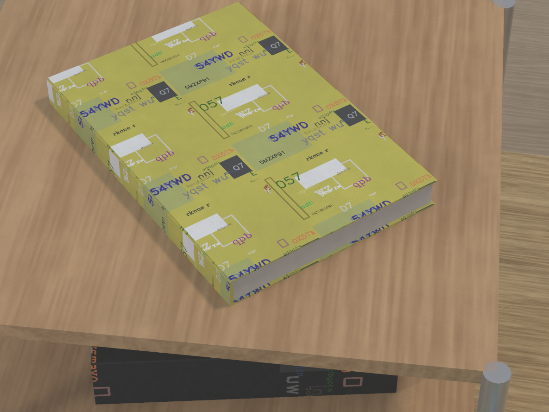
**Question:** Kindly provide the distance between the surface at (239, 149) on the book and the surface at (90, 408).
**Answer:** 19 cm

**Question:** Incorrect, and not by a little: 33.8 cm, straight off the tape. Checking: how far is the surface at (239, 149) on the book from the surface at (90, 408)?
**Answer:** 33.8 cm

